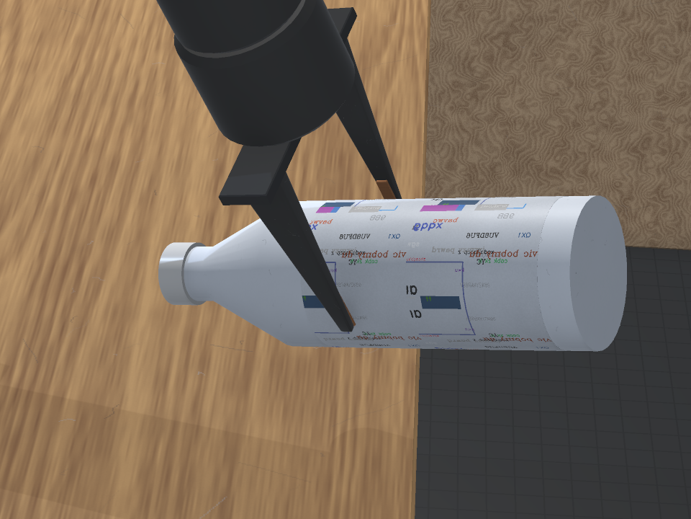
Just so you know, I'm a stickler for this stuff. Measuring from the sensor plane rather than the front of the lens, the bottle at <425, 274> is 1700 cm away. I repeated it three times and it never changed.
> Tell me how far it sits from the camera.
Roughly 97.3 cm. The 1700 cm figure must have the wrong number or unit.
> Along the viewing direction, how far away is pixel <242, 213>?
127.8 cm.
